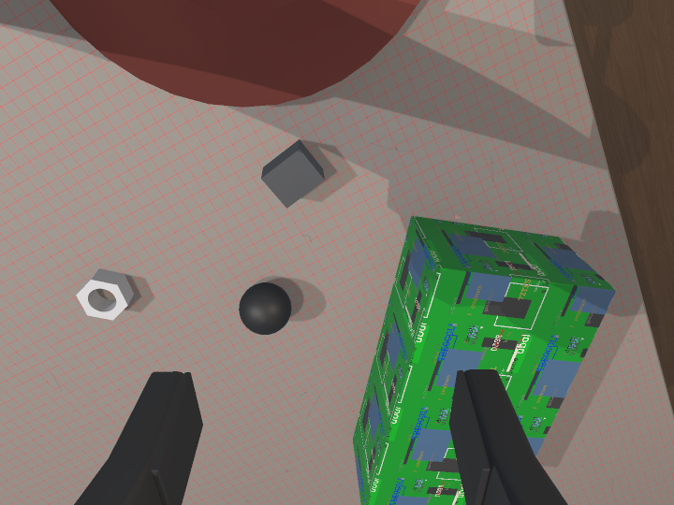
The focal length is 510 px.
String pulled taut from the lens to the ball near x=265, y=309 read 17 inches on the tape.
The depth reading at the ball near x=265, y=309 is 17 inches.
